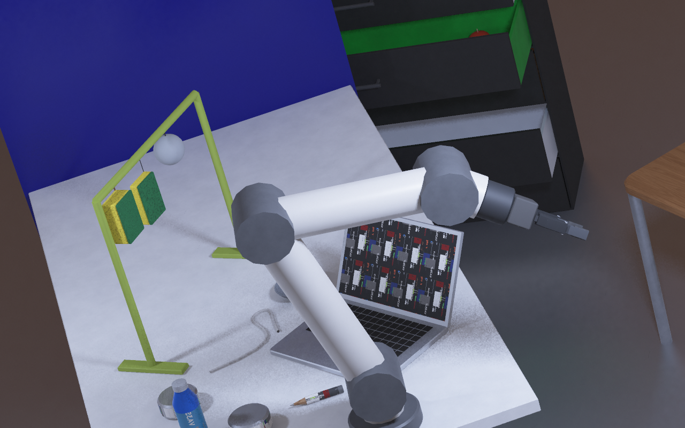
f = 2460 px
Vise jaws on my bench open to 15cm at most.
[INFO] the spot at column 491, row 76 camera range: 620cm.
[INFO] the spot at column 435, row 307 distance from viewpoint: 502cm.
